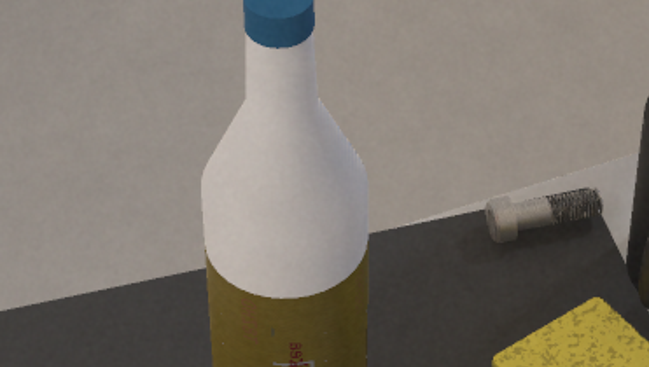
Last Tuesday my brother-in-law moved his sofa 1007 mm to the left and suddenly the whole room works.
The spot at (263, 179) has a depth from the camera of 1055 mm.
